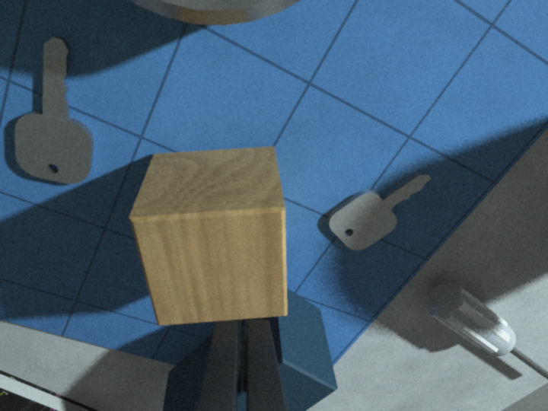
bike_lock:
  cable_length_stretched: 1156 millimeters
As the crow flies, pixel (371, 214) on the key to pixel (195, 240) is 84 millimeters.
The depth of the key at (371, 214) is 179 millimeters.
